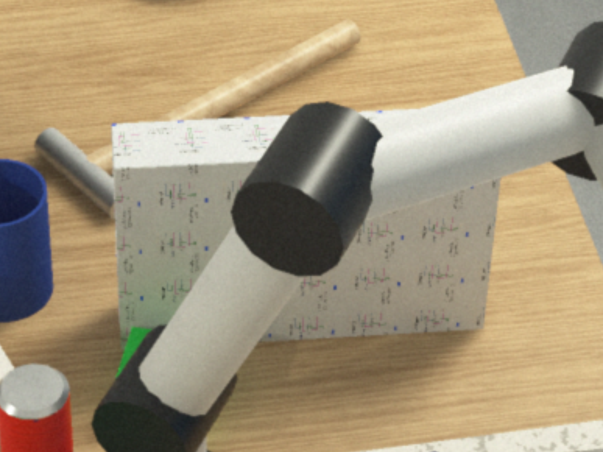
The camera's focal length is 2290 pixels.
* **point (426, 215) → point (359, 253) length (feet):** 0.2
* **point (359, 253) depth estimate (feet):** 5.9
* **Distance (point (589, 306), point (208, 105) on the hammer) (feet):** 1.3
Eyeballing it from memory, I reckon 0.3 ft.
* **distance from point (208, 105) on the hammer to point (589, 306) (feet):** 1.3
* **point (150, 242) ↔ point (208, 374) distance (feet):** 0.8
